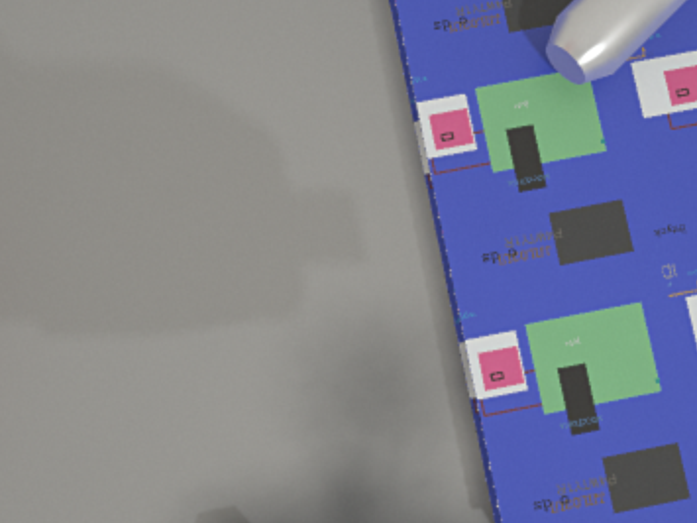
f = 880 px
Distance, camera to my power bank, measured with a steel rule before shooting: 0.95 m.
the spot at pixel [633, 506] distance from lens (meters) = 0.199
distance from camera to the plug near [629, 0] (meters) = 0.196
